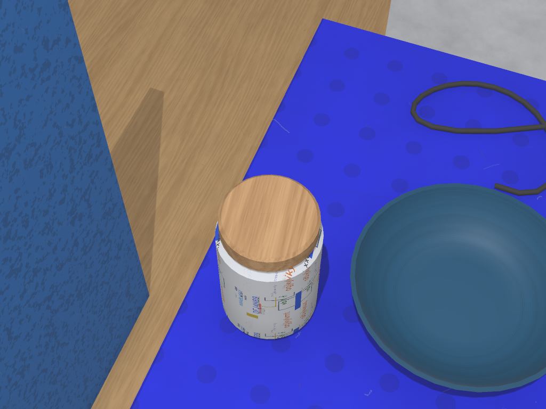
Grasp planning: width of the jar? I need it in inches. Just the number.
2.3
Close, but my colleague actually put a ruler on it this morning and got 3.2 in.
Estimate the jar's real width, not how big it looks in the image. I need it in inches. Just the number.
3.2
